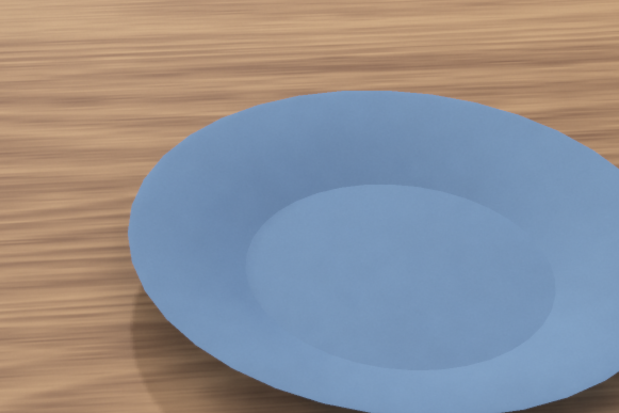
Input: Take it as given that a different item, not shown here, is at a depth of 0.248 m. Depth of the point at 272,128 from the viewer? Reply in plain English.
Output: The distance from the camera to the point at 272,128 is 1.149 m.
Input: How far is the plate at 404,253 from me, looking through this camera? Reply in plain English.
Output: The camera depth at the plate at 404,253 is 1.113 m.
